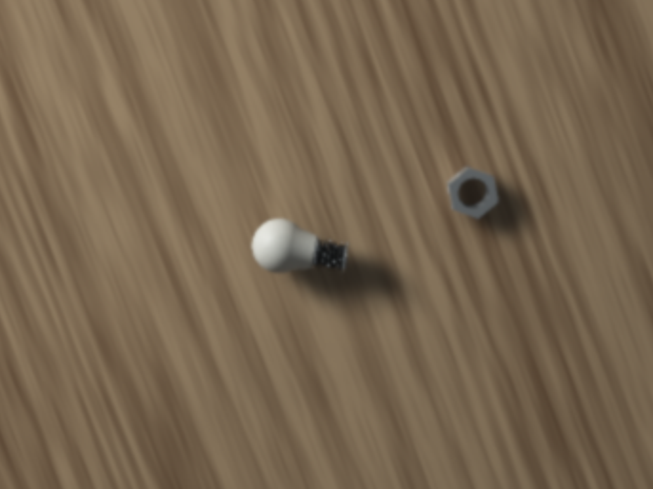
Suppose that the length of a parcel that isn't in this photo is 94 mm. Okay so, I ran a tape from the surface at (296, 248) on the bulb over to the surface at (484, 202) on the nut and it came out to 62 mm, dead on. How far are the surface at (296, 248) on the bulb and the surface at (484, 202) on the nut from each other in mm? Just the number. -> 62
